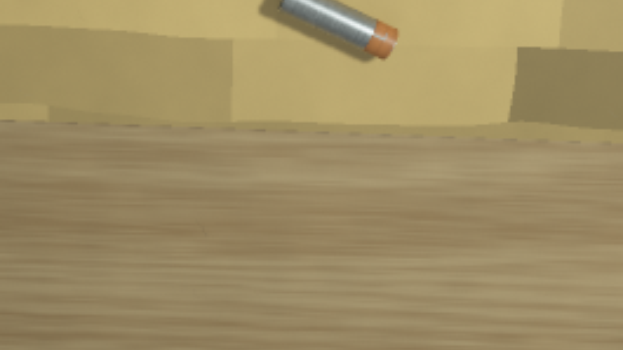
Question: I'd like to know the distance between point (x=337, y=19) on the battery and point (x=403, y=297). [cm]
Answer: Around 15 cm.

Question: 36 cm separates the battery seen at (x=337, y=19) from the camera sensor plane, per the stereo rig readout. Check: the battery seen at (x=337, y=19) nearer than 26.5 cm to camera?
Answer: No.

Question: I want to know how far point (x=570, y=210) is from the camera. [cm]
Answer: Around 41.6 cm.

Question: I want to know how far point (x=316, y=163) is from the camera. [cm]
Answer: Around 40.5 cm.

